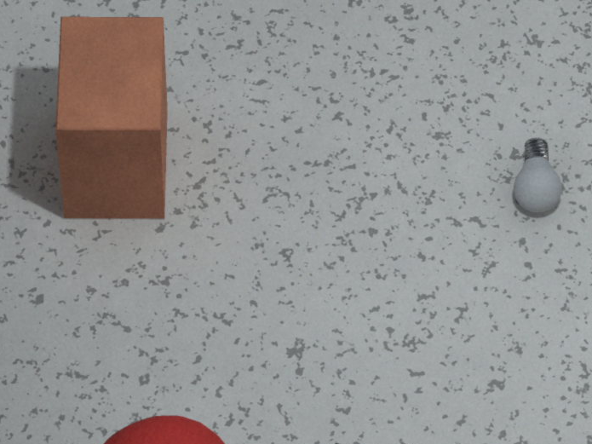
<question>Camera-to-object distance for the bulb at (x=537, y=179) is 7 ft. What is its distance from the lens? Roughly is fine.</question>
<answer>7 ft</answer>
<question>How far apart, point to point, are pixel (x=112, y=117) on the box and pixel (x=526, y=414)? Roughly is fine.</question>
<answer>1 ft</answer>
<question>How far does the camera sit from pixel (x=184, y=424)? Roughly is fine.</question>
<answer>6 ft</answer>
